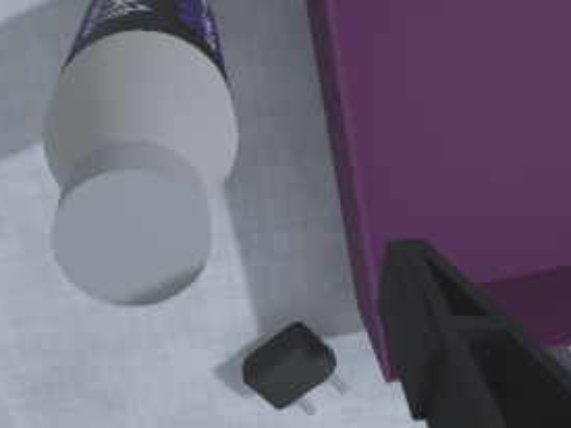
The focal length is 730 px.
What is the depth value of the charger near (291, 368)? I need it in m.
0.328 metres
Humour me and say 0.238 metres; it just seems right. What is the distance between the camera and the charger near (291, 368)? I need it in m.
0.328 metres
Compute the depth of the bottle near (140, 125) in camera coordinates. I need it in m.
0.146 metres
